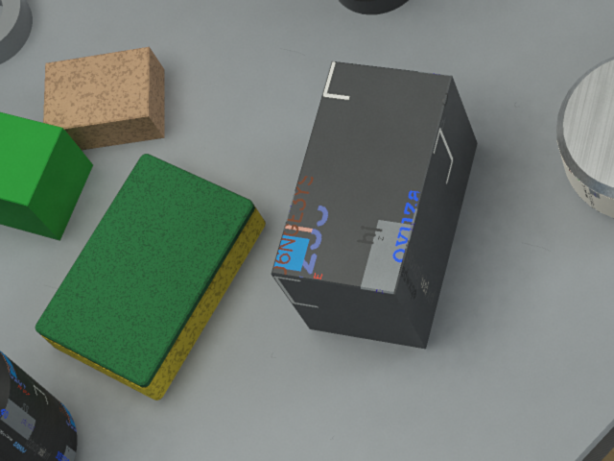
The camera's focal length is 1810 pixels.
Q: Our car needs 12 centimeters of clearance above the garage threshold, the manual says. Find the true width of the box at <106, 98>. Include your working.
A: Depth ≈ 101.8 cm
Endpoints: (44, 109), (163, 91)
Size in pixels = √((163 - 44)² + (109 - 91)²) = 120 px
True size = depth · size in pixels / focal length = 101.8 · 120 / 1810 = 6.7 cm
